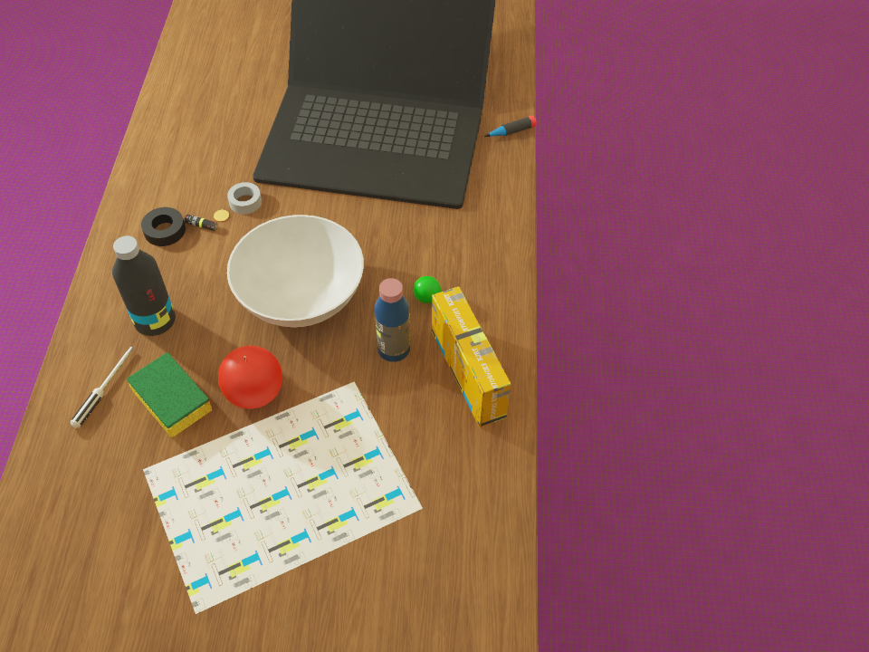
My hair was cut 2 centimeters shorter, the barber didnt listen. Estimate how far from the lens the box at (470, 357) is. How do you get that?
Physical size ≈ 18.7 cm
Endpoints: (438, 292), (501, 418)
Apparent size = √((501 − 438)² + (418 − 292)²) = 141 px
Focal length ≈ 940 px
Distance = focal length × physical size ÷ apparent size = 940 × 18.7 ÷ 141 = 124.7 cm
